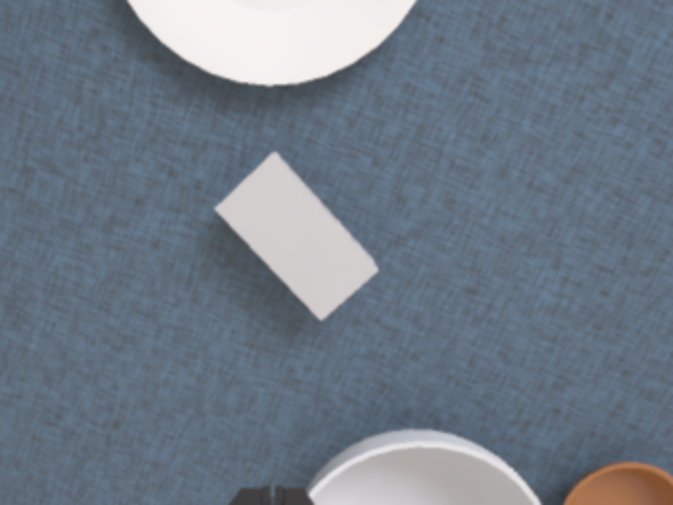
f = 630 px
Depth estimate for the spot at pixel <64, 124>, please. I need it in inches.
13.8 in
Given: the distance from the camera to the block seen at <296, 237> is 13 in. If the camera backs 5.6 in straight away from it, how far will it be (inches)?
18.6 in
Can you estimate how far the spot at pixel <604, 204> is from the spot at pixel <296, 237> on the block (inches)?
6.9 in
